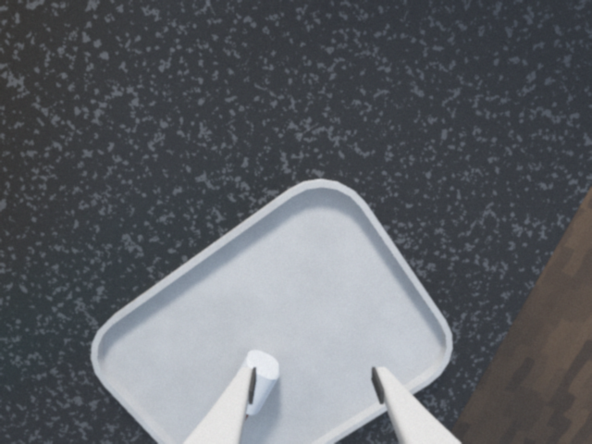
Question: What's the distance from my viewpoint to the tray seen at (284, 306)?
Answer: around 26.8 cm

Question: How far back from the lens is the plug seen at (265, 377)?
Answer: around 24.8 cm

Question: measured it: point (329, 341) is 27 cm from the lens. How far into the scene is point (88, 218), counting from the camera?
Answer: around 25.1 cm

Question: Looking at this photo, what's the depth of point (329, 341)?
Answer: 27 cm

